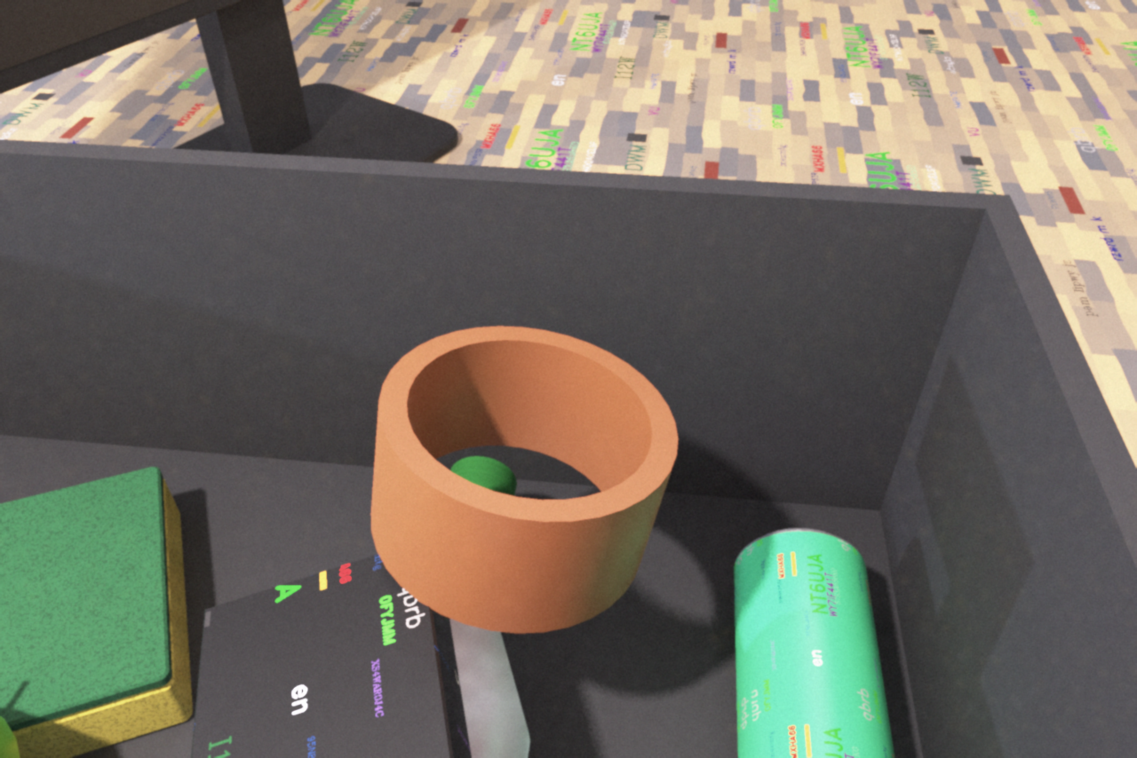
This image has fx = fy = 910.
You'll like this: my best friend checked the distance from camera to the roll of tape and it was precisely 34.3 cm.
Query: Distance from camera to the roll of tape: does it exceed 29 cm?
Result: yep
